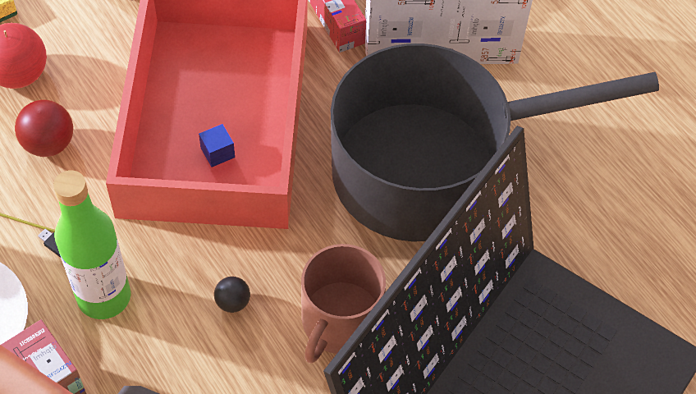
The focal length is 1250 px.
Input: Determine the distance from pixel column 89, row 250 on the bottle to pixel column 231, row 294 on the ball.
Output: That's roughly 17.3cm.
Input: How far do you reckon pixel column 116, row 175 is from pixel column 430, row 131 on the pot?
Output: About 38.2cm.
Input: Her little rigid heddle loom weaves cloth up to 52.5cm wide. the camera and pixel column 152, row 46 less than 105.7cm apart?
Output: No
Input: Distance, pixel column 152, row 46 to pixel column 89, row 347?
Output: Around 41cm.
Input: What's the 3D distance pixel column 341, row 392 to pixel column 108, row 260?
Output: Straight line: 29.5cm.
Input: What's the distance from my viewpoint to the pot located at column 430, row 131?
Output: It's about 151.2cm away.
